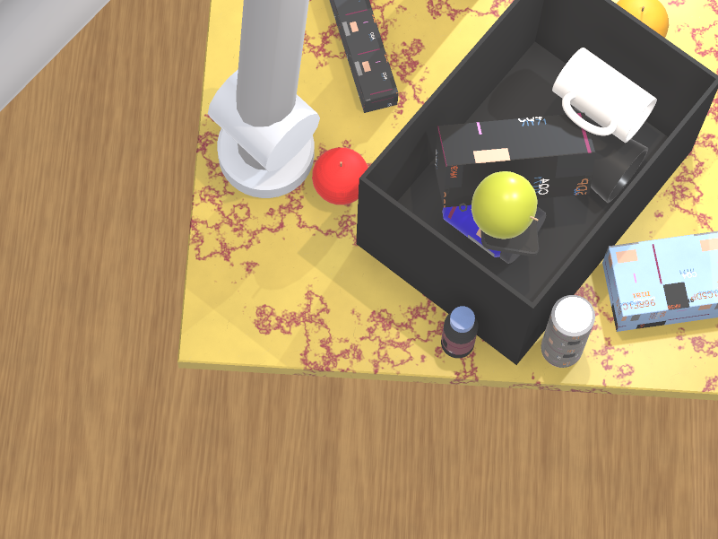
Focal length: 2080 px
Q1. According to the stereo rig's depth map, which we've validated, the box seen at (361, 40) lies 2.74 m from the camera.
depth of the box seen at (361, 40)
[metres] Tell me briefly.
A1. The depth at the box seen at (361, 40) is 2.74 m.

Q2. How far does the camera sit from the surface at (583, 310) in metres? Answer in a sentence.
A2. Along the camera's viewing axis, the surface at (583, 310) is 2.52 m out.

